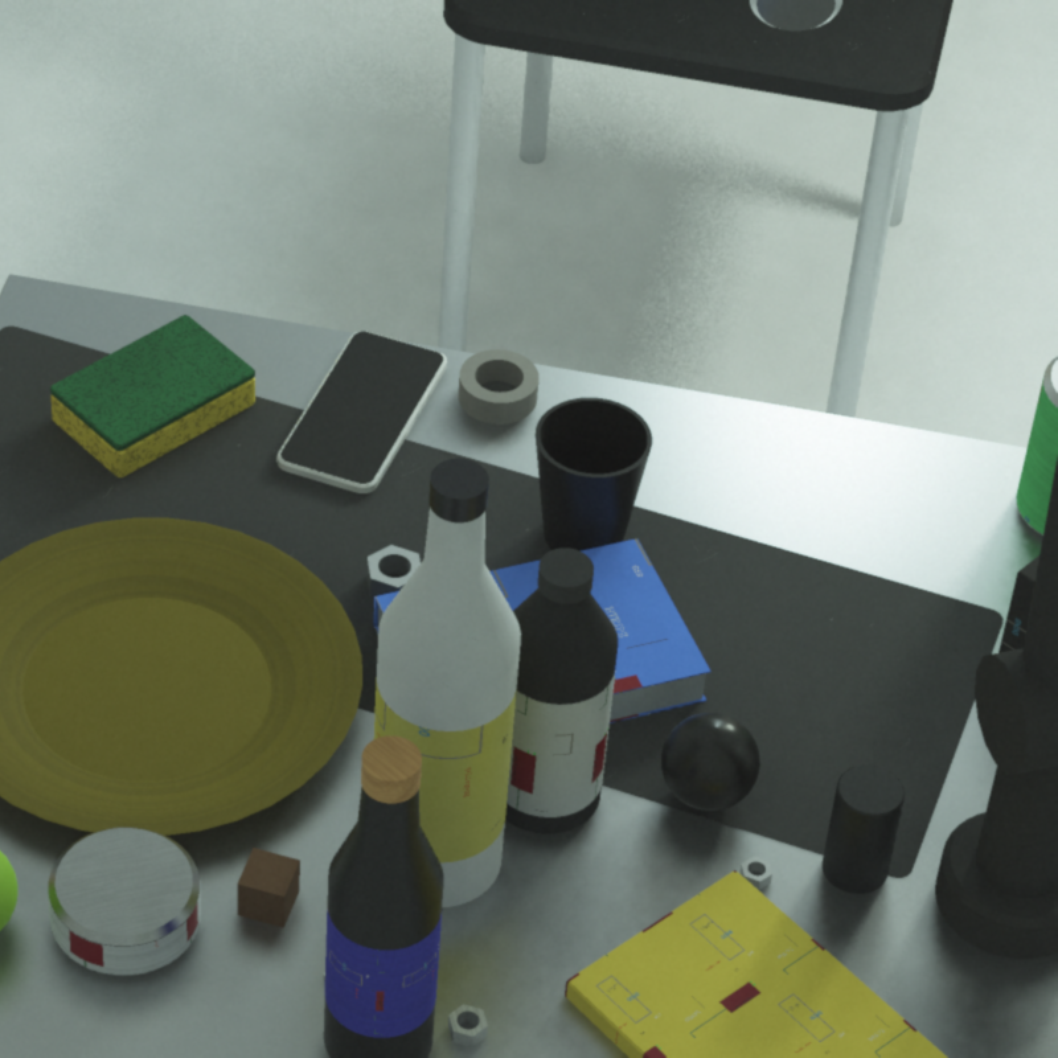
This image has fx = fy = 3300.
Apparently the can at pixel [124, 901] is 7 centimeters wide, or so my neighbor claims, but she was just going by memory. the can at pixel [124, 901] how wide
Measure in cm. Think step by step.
Distance from the camera ≈ 183.2 cm
Edge pixels: (49, 901), (200, 901)
Size in pixels = 200 - 49 = 151 px
True size = distance from the camera · size in pixels / focal length = 183.2 · 151 / 3300 = 8.4 cm
